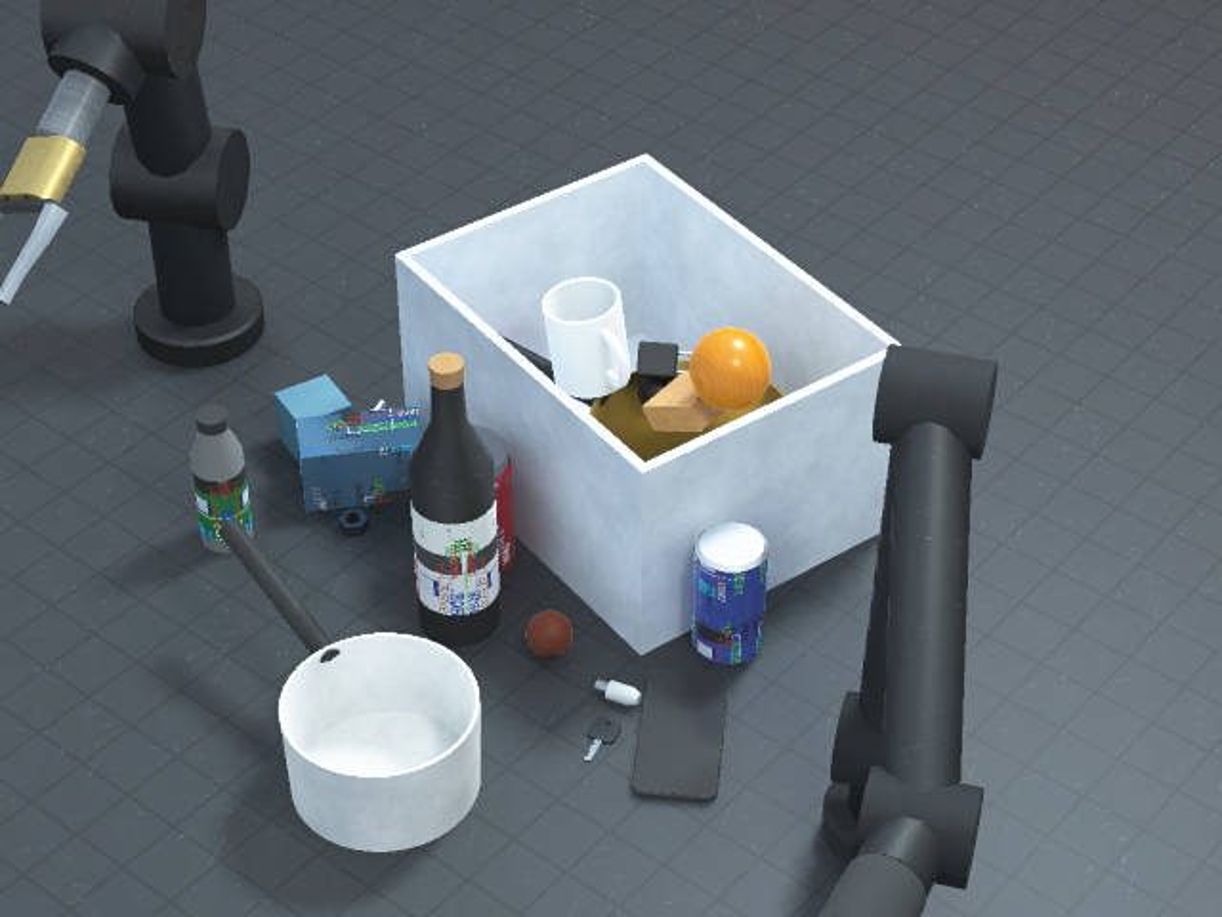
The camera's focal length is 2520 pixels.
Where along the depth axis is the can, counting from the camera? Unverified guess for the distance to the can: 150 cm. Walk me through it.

Actual span ~ 6.3 cm
Edges: (693, 593), (763, 595)
Span in pixels = sqrt((763 - 693)**2 + (595 - 593)**2) = 70 px
Depth = focal length * actual span / span in pixels = 2520 * 6.3 / 70 = 226.8 cm
